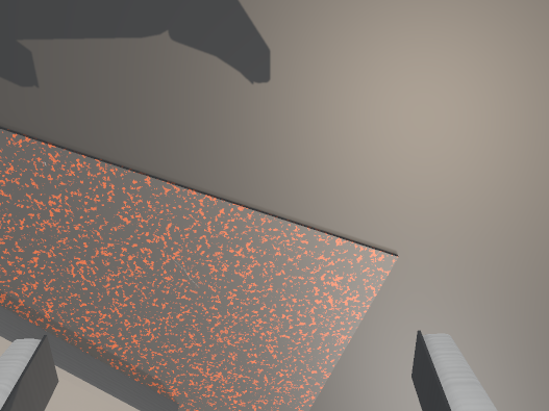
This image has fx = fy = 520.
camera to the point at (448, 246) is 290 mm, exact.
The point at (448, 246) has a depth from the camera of 290 mm.
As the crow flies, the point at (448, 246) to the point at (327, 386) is 125 mm.
